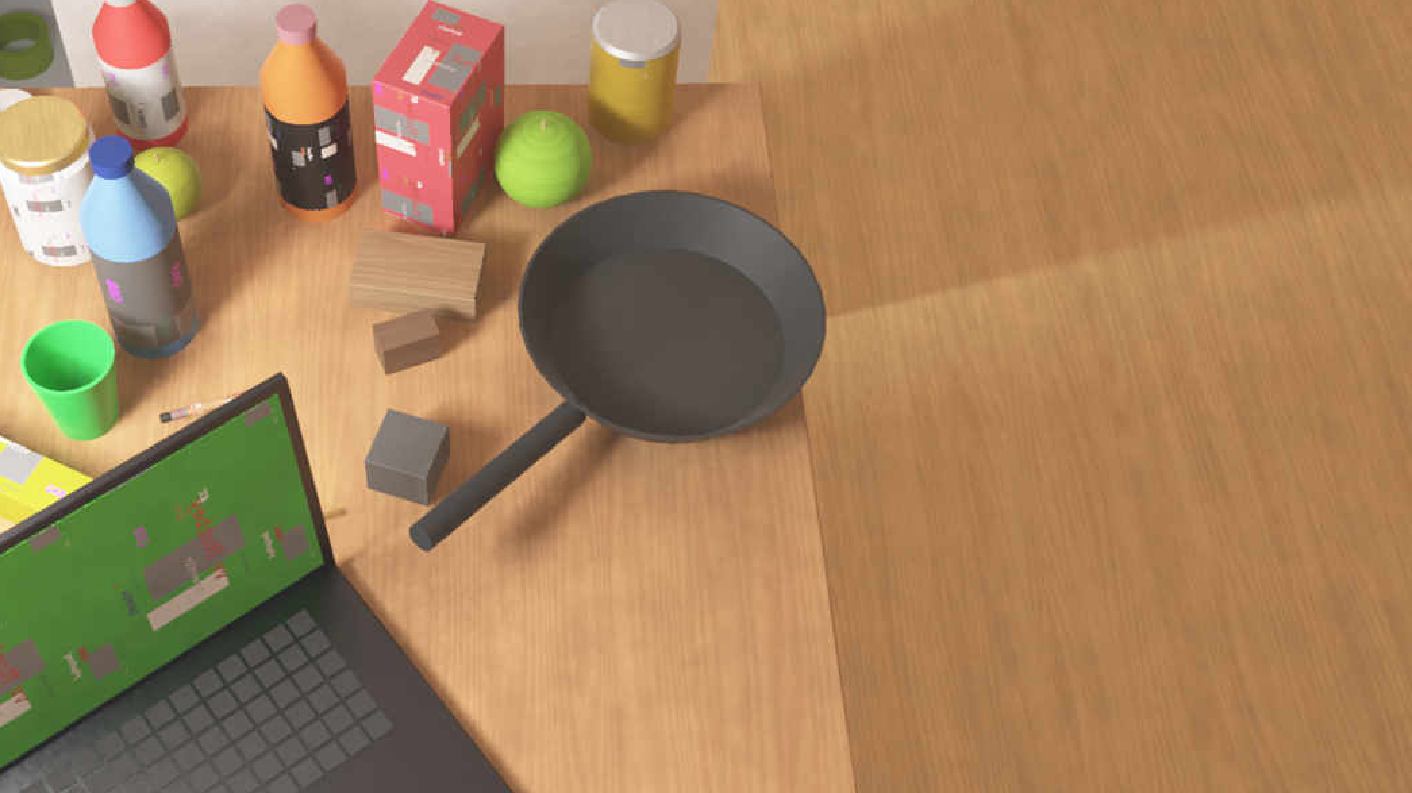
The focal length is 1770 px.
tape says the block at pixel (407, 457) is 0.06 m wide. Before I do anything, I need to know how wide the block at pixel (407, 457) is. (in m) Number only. 0.06
